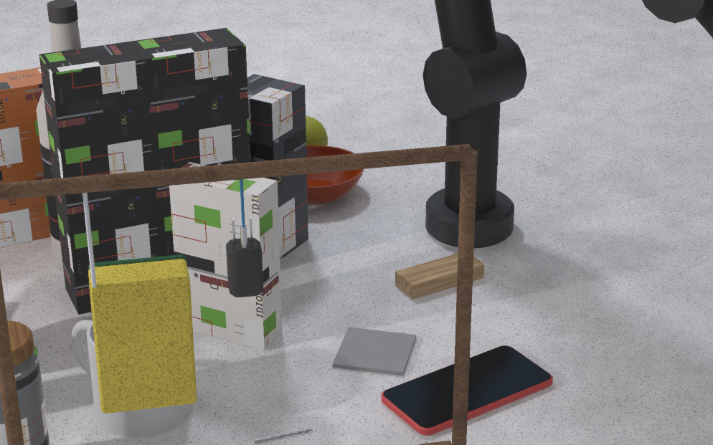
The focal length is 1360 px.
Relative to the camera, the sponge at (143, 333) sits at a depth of 100.8 centimeters.
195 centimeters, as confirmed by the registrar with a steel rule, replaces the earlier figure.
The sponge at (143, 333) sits 195 centimeters from the camera.
